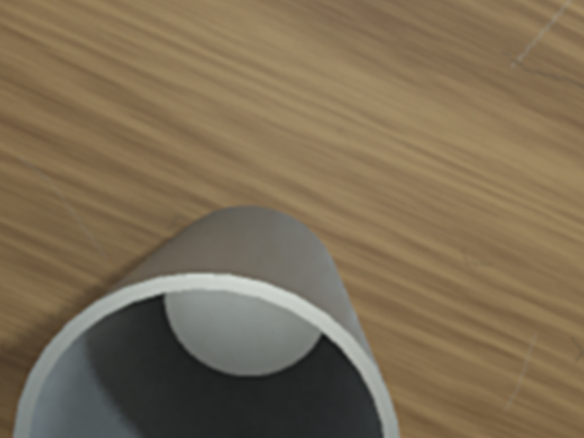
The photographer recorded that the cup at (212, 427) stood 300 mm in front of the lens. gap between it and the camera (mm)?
300 mm.
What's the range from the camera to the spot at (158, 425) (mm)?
Approximately 288 mm.
